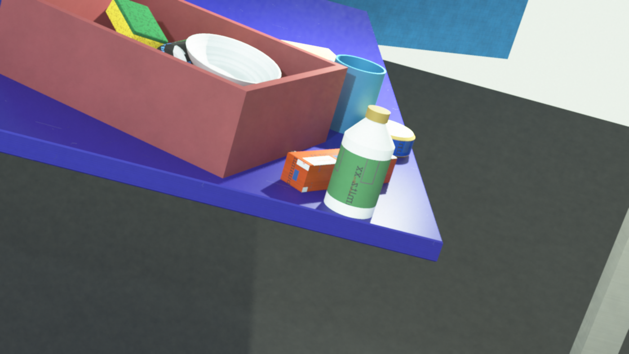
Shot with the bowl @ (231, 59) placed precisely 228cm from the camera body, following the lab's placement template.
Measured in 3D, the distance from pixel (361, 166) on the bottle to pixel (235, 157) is 23cm.
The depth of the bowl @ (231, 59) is 228cm.
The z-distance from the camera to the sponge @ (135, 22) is 222cm.
